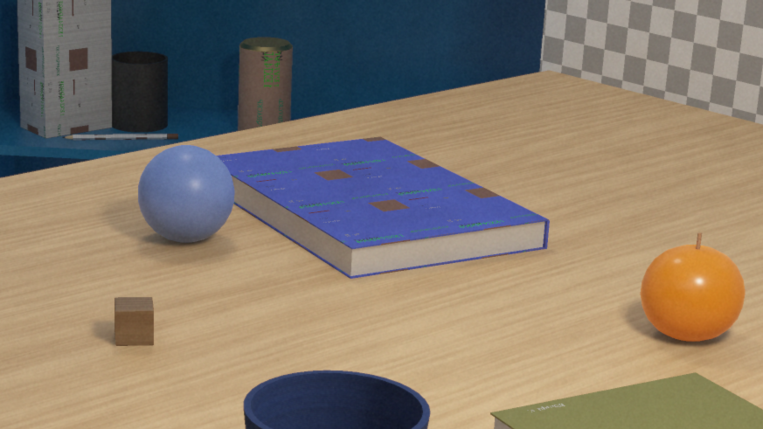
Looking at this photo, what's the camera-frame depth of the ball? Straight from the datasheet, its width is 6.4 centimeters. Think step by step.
Actual span = 6.4 cm (as stated)
Edges: (138, 193), (233, 193)
Span in pixels = 233 - 138 = 95 px
Focal length ≈ 1760 px
Depth = focal length * actual span / span in pixels = 1760 * 6.4 / 95 = 118.6 cm
